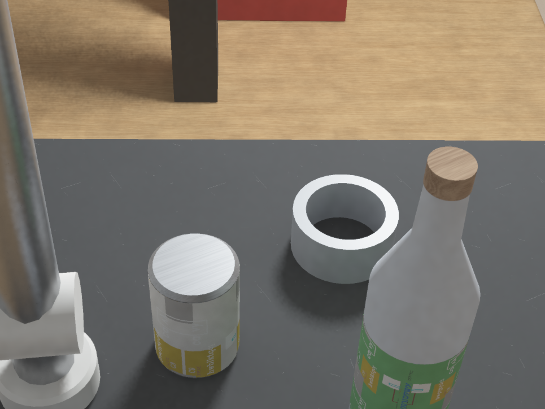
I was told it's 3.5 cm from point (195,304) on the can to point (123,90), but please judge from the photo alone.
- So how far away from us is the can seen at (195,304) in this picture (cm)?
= 72.4
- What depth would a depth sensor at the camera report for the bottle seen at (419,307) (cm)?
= 60.2
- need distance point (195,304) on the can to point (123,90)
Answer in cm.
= 157
